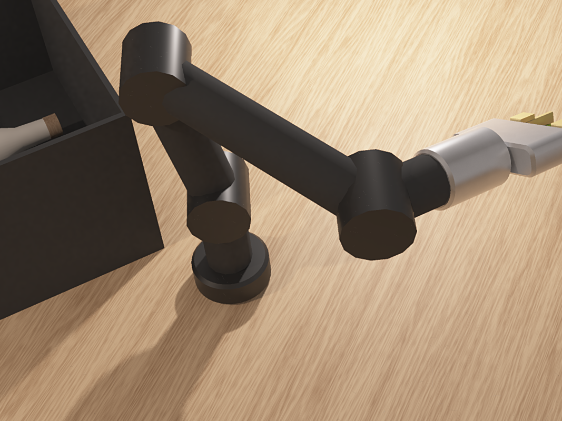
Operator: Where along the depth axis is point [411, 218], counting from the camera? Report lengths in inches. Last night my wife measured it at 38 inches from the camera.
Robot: 38 inches
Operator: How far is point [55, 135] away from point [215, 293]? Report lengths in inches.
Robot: About 14.2 inches
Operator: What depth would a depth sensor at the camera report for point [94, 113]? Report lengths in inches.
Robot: About 54.3 inches
